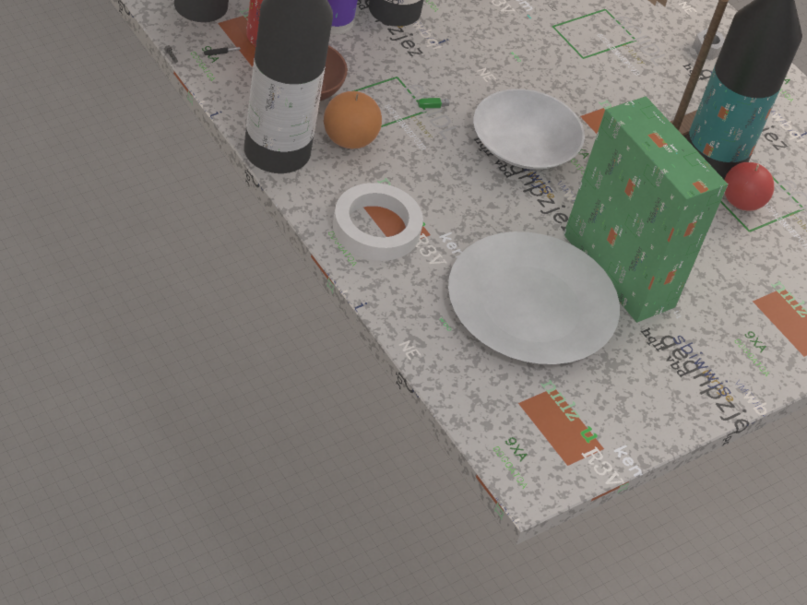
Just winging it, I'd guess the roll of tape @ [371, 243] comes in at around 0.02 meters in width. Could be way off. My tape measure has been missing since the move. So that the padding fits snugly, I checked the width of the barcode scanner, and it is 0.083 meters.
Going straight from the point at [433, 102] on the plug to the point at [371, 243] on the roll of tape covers 0.29 meters.
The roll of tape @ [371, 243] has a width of 0.11 meters.
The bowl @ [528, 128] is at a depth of 2.29 meters.
